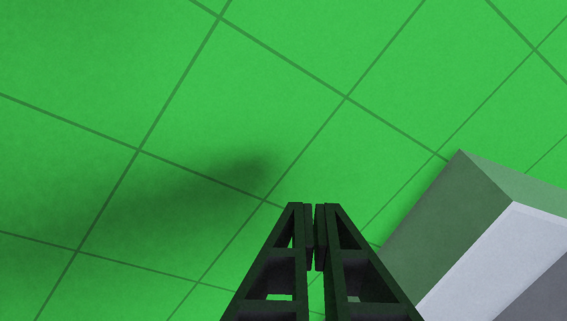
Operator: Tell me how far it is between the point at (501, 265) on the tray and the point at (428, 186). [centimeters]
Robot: Around 8.4 centimetres
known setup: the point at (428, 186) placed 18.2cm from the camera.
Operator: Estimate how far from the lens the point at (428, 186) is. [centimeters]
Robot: 18.2 centimetres
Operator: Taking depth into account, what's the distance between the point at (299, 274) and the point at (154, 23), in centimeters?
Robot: Around 7.9 centimetres
